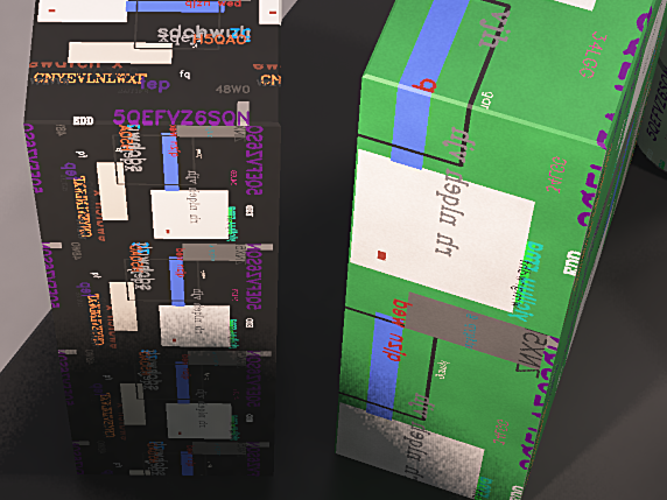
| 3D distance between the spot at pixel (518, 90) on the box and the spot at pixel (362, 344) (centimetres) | 13.8 |
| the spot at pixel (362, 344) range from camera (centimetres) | 63.1 |
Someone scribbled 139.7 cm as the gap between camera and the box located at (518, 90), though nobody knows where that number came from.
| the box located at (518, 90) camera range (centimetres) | 51.9 |
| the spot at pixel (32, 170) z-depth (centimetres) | 53.8 |
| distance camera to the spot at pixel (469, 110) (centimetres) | 51.7 |
